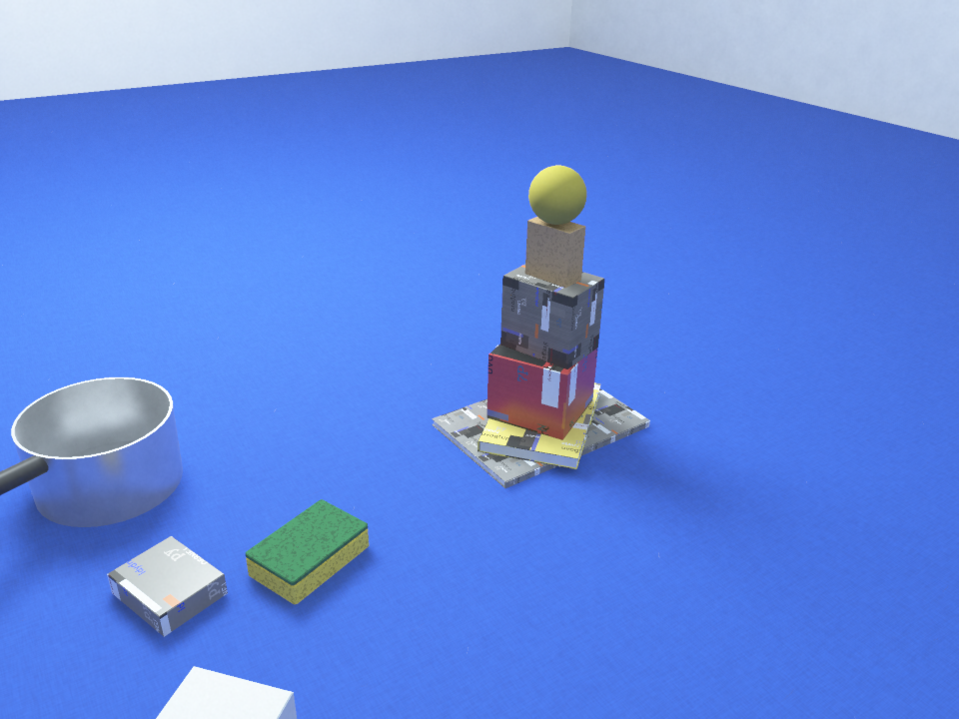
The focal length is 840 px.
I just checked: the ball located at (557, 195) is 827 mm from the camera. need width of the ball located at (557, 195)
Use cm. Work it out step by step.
Depth ≈ 82.7 cm (your figure)
Opposite edges: (537, 215), (578, 173)
Size in the image = √((578 − 537)² + (215 − 173)²) = 59 px
Real size = depth × size in the image / focal length = 82.7 × 59 / 840 = 5.8 cm
